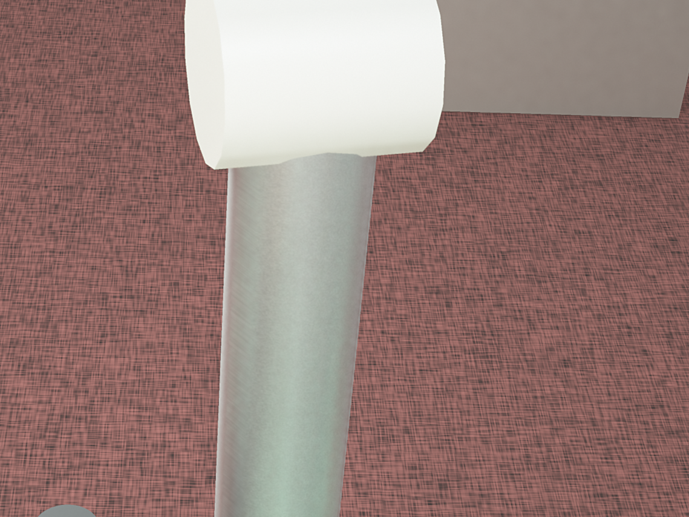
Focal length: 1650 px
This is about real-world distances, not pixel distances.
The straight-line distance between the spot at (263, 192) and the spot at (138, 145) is 207.2 cm.
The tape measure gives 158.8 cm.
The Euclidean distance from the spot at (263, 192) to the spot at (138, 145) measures 158.8 cm.
